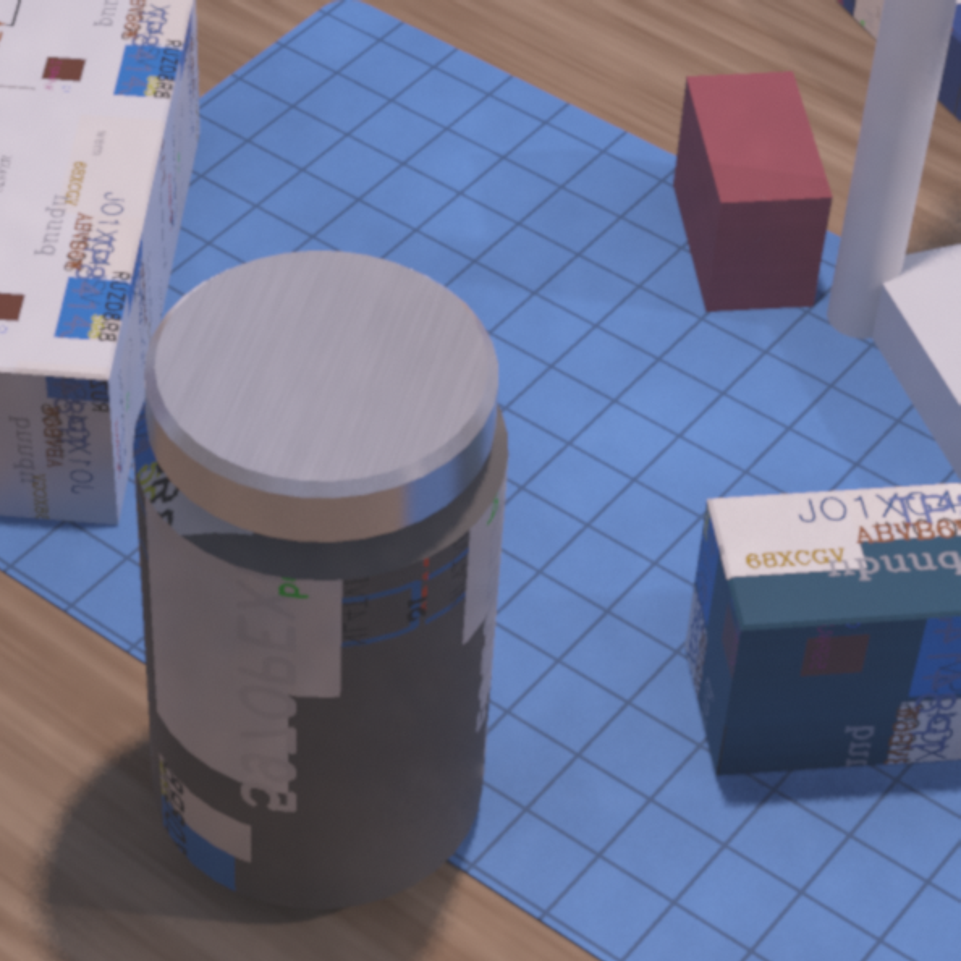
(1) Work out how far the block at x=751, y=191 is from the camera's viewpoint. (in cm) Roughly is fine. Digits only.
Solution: 67
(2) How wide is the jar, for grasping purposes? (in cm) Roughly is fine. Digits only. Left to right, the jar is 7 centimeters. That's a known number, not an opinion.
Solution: 7
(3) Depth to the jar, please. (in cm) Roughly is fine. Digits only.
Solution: 52
